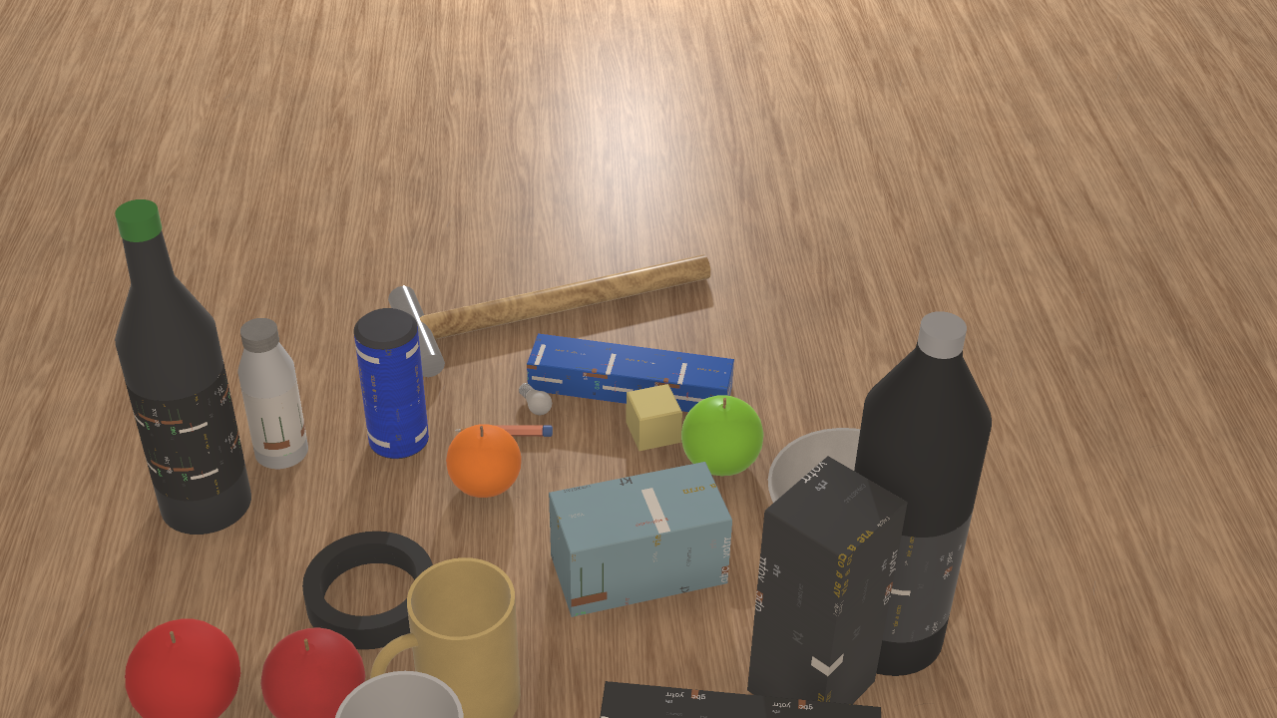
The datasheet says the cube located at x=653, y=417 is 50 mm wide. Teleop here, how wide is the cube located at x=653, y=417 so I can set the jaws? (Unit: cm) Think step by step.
Actual size = 5.0 cm (your figure)
So the width is 5.0 cm.
